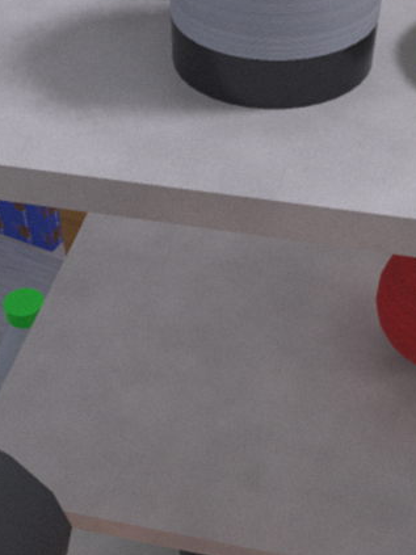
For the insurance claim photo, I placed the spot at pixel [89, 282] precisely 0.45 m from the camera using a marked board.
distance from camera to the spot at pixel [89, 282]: 0.45 m
